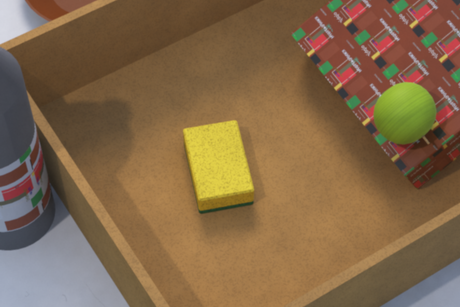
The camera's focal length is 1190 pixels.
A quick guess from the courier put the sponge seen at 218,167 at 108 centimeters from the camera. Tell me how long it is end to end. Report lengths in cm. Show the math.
Depth ~ 124.5 cm
Endpoints: (209, 124), (228, 208)
Size in pixels = sqrt((228 - 209)**2 + (208 - 124)**2) = 86 px
True size = depth * size in pixels / focal length = 124.5 * 86 / 1190 = 9.0 cm
